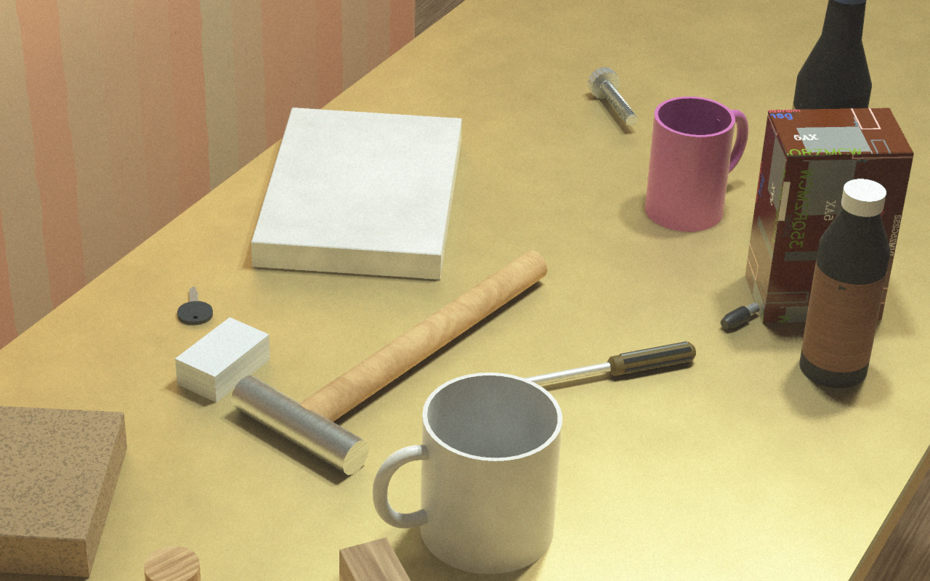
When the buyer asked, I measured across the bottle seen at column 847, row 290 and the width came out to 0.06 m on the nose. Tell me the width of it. 0.06 m
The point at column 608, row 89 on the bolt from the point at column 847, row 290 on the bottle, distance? 0.53 m
